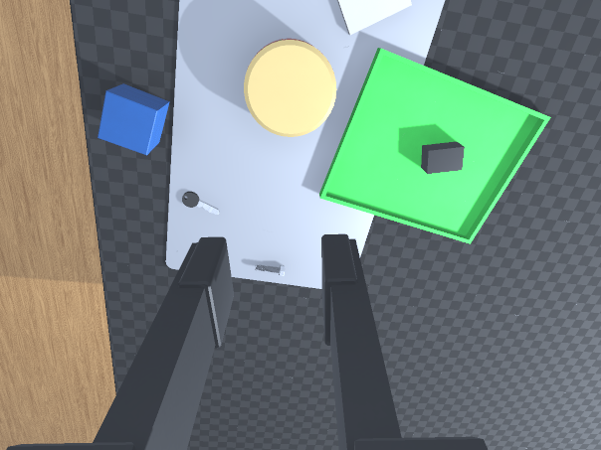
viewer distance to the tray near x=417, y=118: 39.7 cm.
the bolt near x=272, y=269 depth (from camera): 47 cm.
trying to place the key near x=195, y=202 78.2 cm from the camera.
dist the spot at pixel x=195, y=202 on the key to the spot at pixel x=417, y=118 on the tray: 25.5 cm.
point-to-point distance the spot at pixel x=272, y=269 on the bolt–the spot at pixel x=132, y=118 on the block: 22.7 cm.
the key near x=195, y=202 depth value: 42.8 cm.
